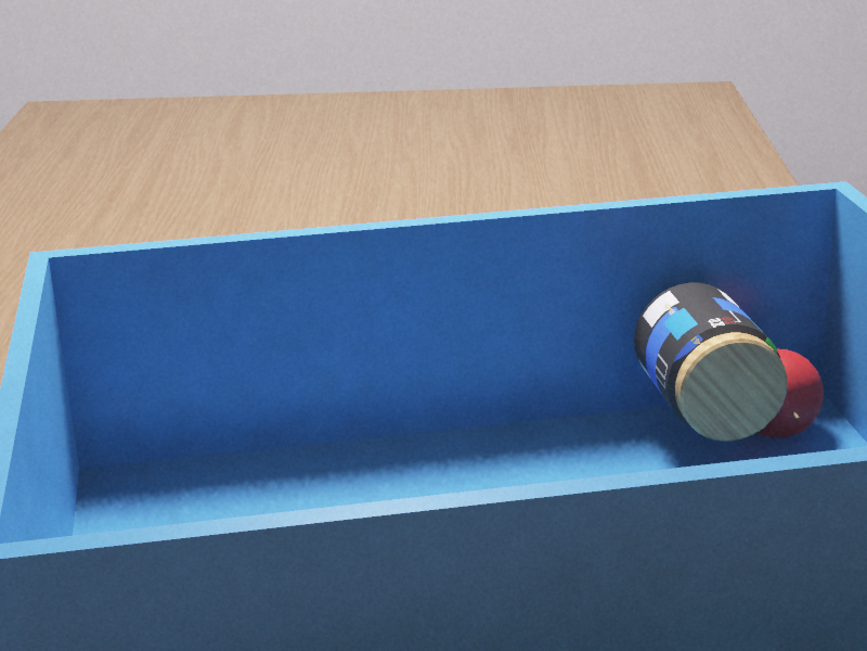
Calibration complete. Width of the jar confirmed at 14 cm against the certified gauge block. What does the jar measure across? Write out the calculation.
Physical size = 14.0 cm (from the question)
Answer: 14.0 cm
